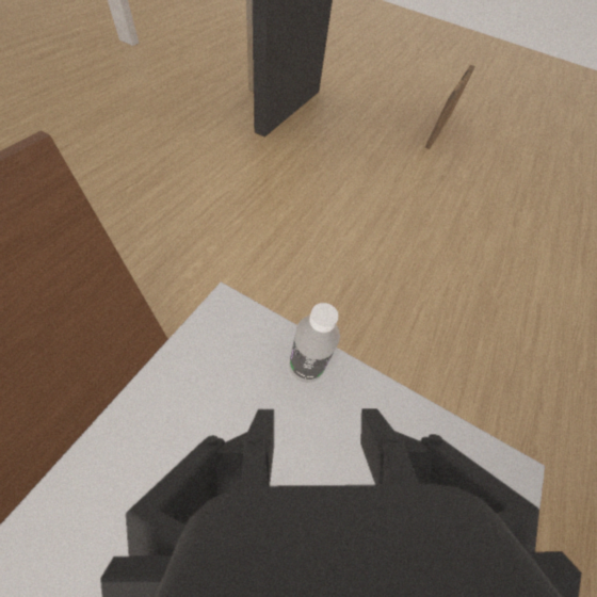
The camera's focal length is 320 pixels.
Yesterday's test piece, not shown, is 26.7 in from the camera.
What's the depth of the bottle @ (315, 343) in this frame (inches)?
around 14.6 in
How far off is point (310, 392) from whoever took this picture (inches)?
around 18.3 in
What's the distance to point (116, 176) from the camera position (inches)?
around 63.7 in
